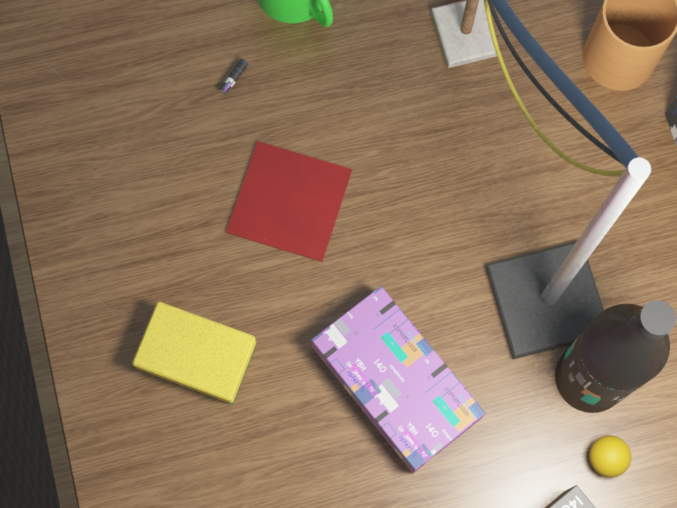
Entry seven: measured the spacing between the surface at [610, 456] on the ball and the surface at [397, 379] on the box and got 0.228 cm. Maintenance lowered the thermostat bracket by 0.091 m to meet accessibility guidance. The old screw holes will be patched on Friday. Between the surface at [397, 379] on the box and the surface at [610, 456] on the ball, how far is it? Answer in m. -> 0.228 cm can't be right. It looks like about 0.228 m.
